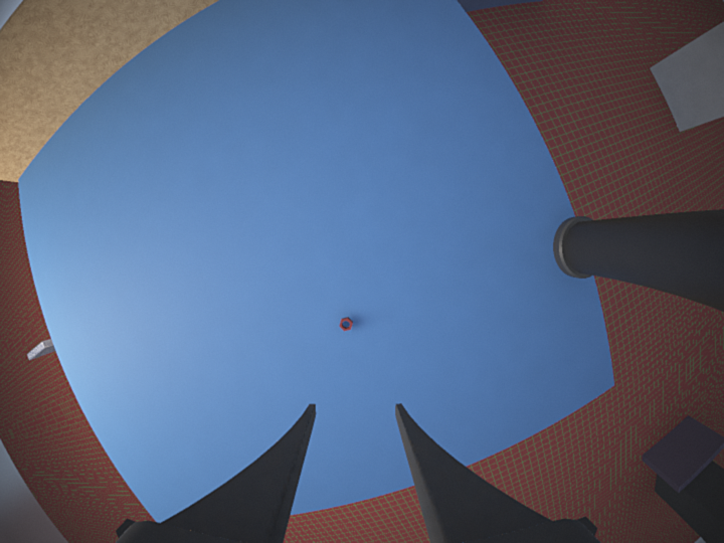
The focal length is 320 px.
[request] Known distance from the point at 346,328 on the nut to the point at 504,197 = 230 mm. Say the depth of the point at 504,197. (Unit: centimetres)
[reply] Approx. 33.4 cm
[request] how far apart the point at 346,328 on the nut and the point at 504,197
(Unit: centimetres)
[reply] 23 cm
